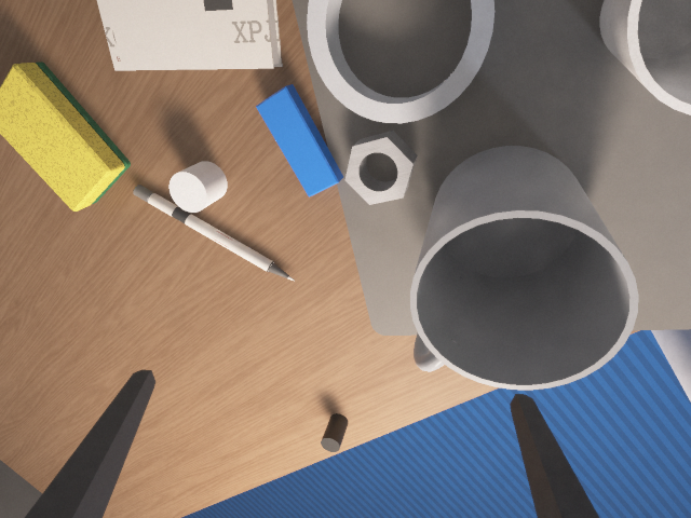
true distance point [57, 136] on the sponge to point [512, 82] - 31.3 cm.
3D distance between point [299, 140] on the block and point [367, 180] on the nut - 5.1 cm.
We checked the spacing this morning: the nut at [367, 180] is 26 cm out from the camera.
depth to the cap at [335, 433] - 35.9 cm.
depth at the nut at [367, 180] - 26 cm.
